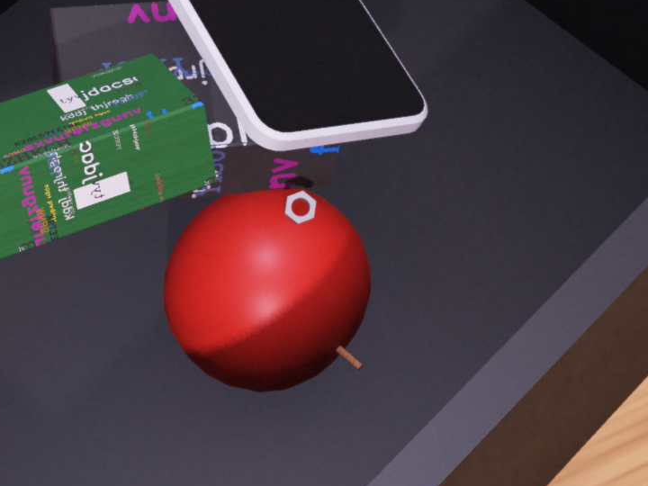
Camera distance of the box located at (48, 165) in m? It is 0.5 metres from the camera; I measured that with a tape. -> Depth: 0.5 metres.
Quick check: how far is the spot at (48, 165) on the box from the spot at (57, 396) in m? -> 0.143 metres
